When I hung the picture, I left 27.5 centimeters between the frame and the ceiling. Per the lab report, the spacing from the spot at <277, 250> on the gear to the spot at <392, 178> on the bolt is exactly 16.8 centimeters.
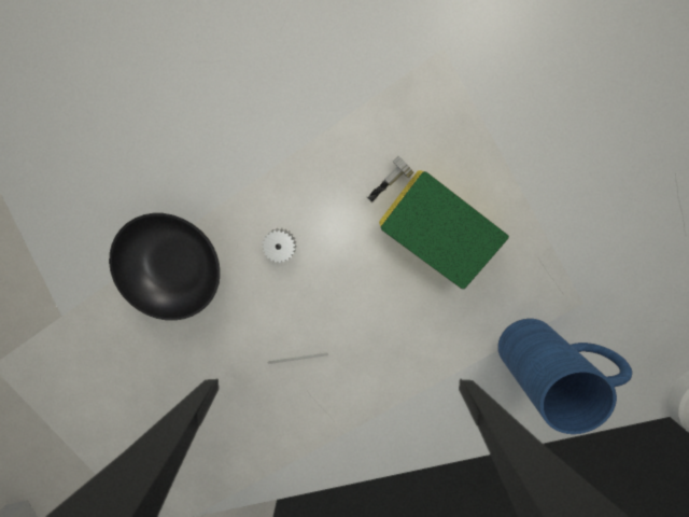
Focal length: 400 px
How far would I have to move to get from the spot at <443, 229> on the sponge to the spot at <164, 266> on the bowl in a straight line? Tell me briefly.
36.1 centimeters

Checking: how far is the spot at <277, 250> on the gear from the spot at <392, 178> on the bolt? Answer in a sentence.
It comes to 16.8 centimeters.

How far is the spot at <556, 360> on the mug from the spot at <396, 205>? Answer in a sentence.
It comes to 24.4 centimeters.

